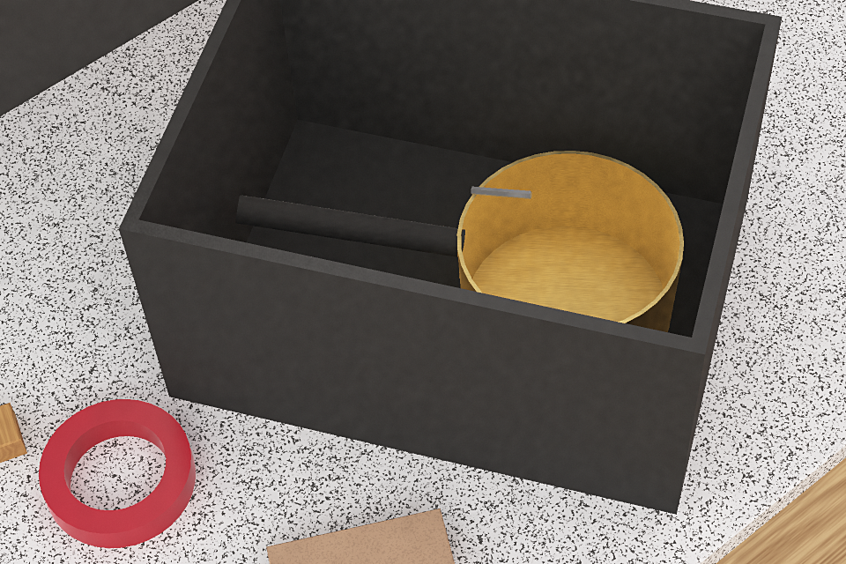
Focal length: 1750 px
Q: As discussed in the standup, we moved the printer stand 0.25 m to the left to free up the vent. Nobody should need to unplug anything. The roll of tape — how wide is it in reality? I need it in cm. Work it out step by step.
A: Distance ≈ 130.1 cm
Endpoints: (44, 498), (190, 449)
Span in pixels = √((190 - 44)² + (498 - 449)²) = 154 px
Physical span = distance × span in pixels / focal length = 130.1 × 154 / 1750 = 11.4 cm
